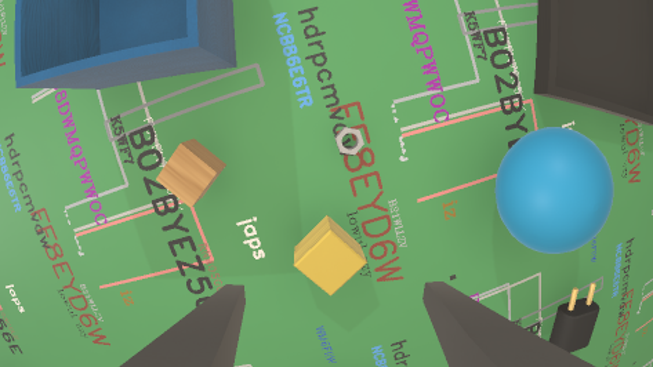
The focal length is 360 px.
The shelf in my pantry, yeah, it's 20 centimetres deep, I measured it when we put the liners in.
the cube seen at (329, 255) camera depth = 17.3 centimetres.
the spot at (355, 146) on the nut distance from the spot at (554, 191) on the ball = 9.9 centimetres.
